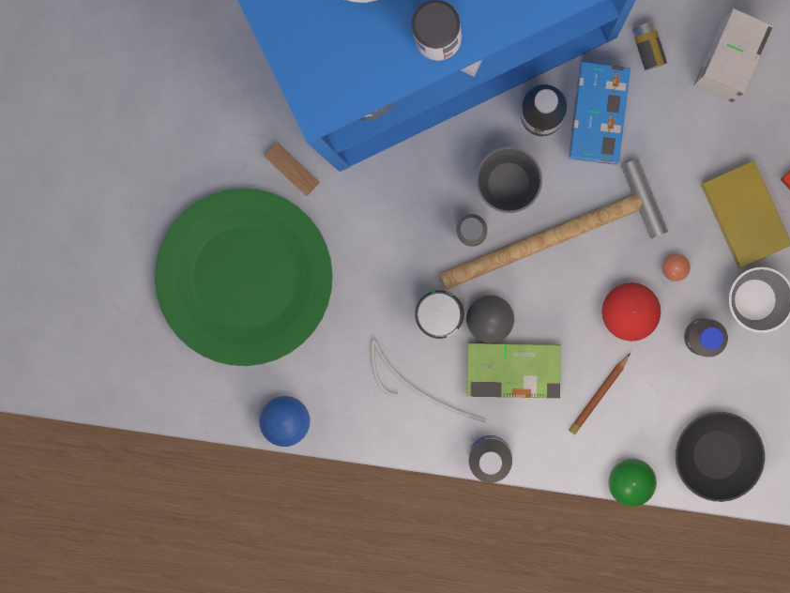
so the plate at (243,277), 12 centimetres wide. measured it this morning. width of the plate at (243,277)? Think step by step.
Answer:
Real size = 12.0 cm, as given
So the width is 12.0 cm.
